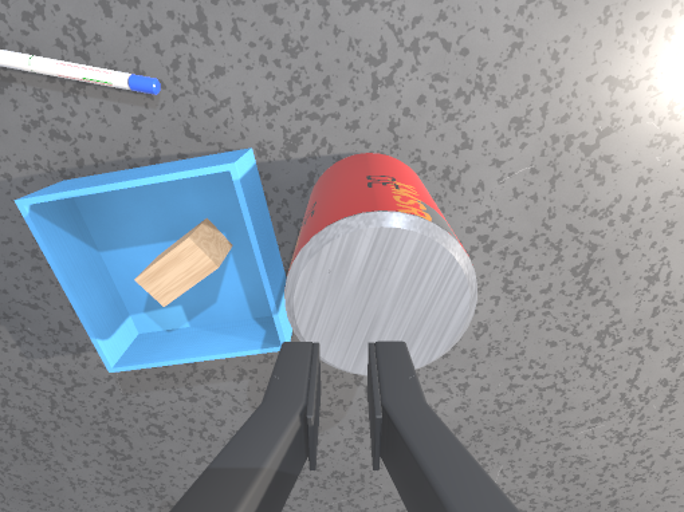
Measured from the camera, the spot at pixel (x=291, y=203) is 9.7 inches away.
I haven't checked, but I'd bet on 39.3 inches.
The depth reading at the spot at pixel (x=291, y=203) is 9.7 inches.
